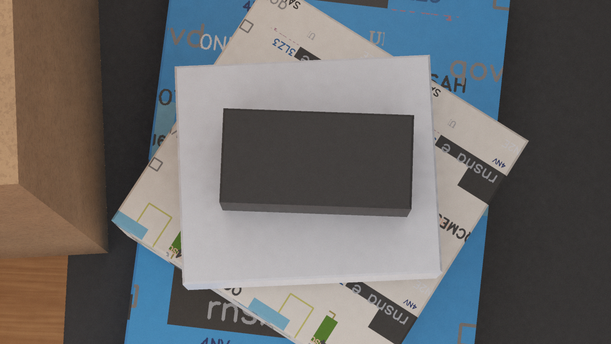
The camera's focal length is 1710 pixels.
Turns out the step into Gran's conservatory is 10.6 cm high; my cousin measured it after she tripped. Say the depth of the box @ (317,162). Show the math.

Real span ≈ 3.5 cm
Endpoints: (315, 213), (318, 112)
Apparent span = √((318 - 315)² + (213 - 112)²) = 101 px
Distance from the camera = focal length · real span / apparent span = 1710 · 3.5 / 101 = 59.3 cm
